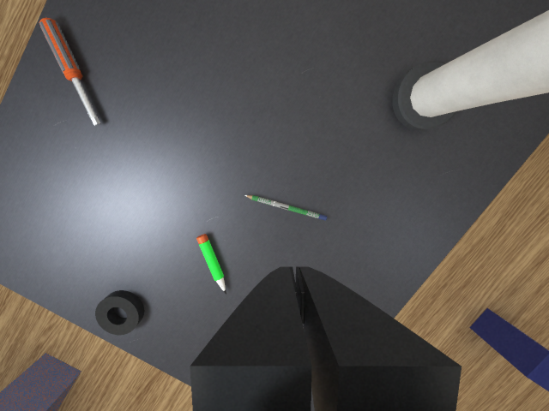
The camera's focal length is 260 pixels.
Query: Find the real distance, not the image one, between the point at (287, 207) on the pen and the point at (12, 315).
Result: 1715 mm
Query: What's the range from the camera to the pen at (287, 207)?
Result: 394 mm
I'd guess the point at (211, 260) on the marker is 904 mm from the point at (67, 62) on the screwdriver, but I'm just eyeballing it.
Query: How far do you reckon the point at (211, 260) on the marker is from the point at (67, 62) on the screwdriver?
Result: 336 mm
